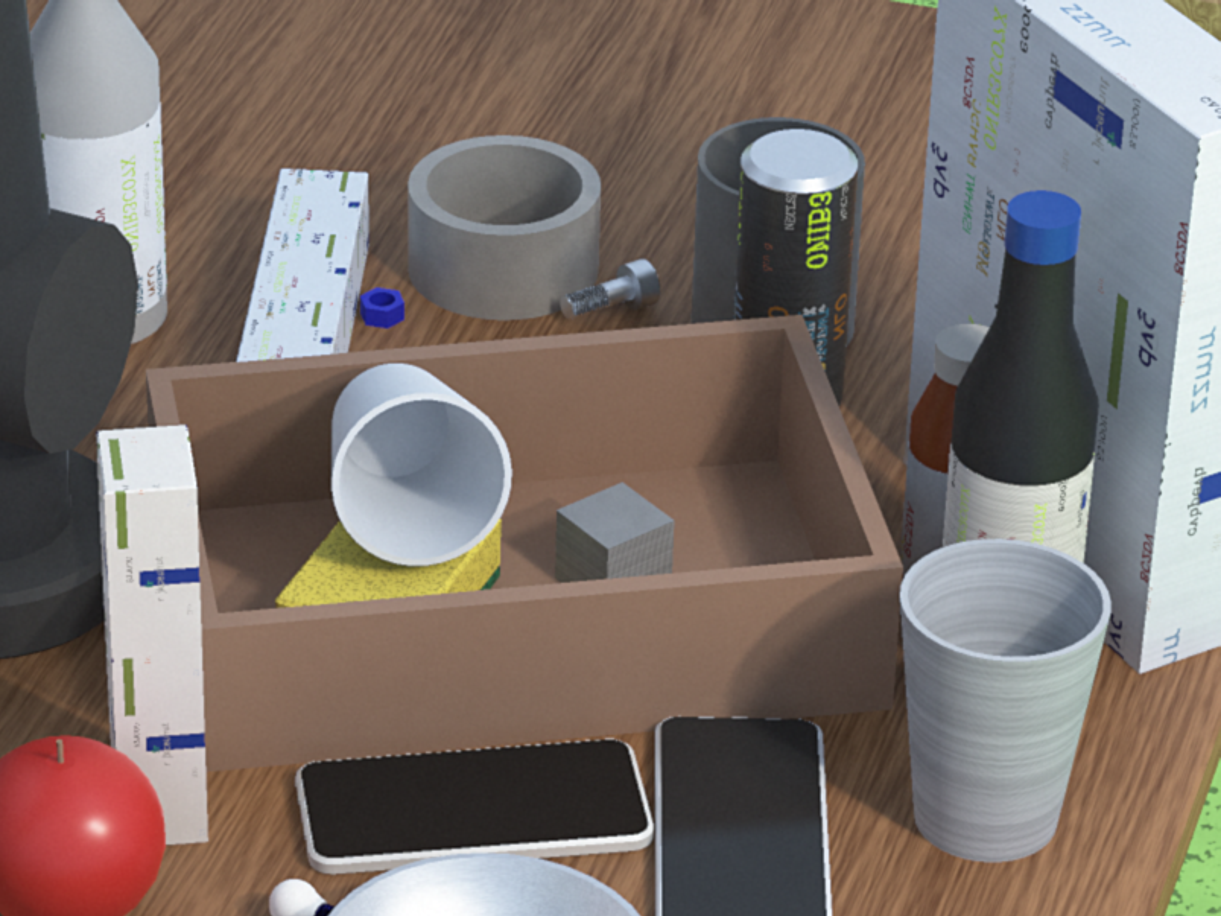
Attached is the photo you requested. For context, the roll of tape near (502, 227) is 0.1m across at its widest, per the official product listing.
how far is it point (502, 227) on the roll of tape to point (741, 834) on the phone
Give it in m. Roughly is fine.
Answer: It comes to 0.5m.
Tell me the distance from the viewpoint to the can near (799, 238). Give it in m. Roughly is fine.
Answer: Depth: 2.4m.
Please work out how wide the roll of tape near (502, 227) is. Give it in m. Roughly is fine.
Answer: 0.1m
